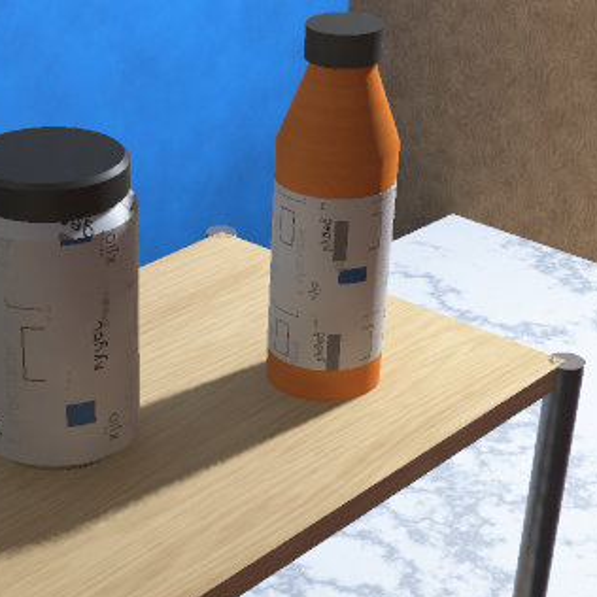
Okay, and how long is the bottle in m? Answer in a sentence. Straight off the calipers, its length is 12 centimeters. The stated value is 0.12 m.
